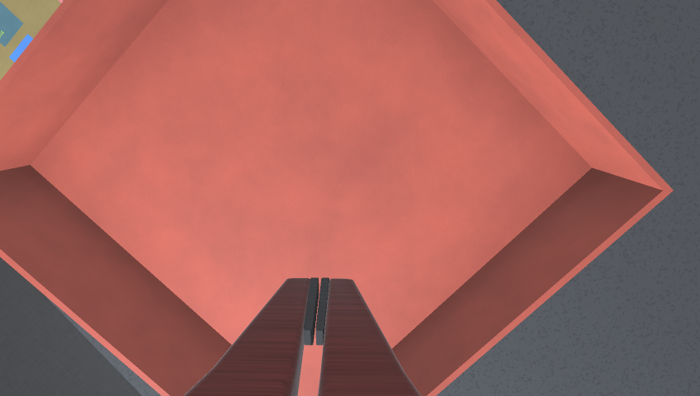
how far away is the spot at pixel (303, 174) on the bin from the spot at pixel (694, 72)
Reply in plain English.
Approximately 0.267m.
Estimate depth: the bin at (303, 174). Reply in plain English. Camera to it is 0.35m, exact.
0.35m.
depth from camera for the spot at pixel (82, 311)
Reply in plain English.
0.291m.
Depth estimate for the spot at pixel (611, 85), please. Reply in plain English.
It's 0.333m away.
